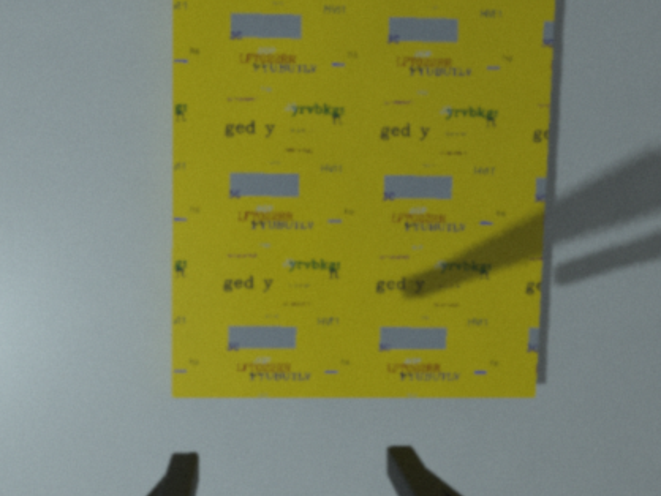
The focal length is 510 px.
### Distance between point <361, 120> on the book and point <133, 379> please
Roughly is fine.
0.16 meters

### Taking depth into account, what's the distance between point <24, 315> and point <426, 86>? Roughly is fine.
0.21 meters

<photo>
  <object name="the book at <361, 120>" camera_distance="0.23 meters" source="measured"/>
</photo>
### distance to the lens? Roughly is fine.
0.23 meters

